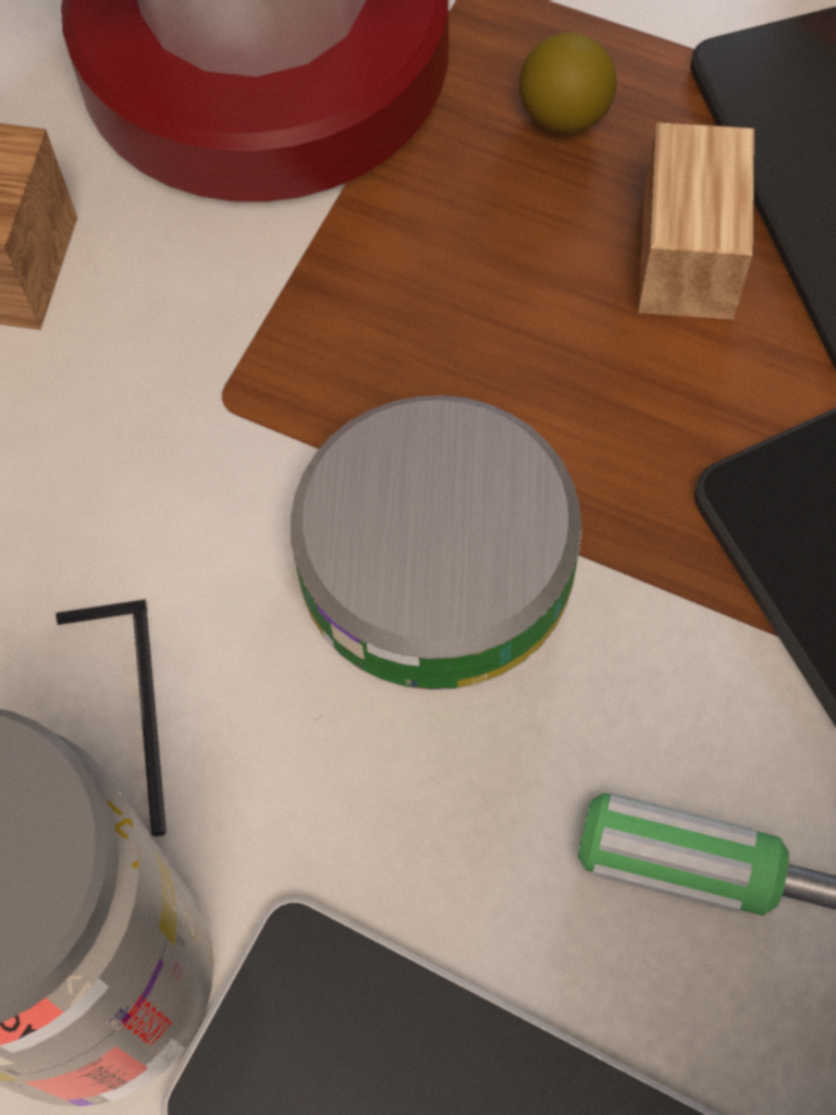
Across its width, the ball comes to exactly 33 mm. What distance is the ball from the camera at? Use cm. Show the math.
True size: about 3.3 cm (given)
Edge pixels: (519, 83), (616, 83)
Size in pixels = 616 - 519 = 97 px
Focal length: about 1550 px
Distance = focal length * true size / size in pixels = 1550 * 3.3 / 97 = 52.7 cm
